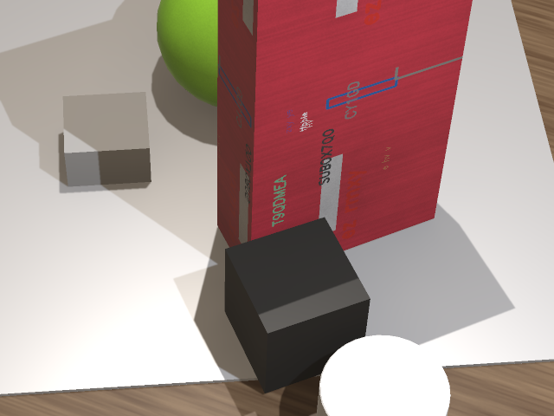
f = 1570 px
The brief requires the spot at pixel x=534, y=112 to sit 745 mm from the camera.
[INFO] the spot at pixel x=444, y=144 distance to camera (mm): 640
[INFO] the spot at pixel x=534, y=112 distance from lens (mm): 720
